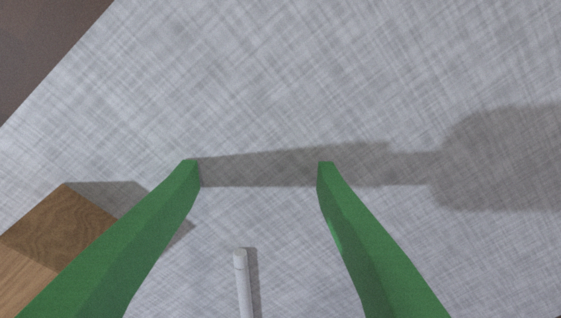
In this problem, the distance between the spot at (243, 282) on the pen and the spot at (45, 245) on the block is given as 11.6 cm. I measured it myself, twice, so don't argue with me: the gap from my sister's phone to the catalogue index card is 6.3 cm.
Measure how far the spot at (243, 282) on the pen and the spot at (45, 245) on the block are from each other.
11.6 cm
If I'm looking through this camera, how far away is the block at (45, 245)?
about 14.5 cm
